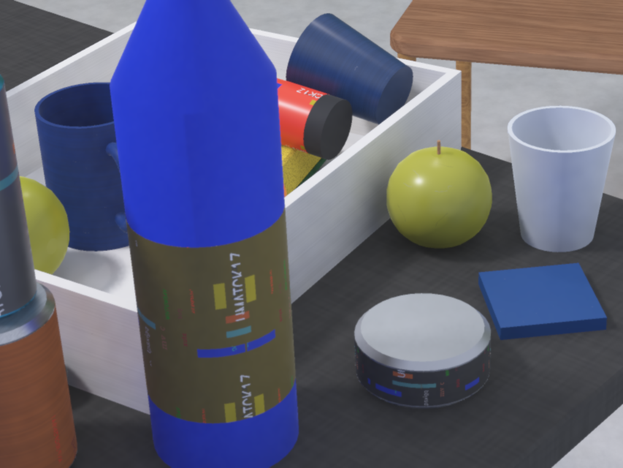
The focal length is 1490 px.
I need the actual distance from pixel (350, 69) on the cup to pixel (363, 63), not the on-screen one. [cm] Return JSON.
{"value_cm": 1.1}
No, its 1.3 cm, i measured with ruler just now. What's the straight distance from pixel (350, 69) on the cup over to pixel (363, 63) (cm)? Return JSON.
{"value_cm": 1.3}
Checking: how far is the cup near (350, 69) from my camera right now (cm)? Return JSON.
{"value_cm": 137.2}
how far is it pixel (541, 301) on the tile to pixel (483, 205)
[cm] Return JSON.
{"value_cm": 11.2}
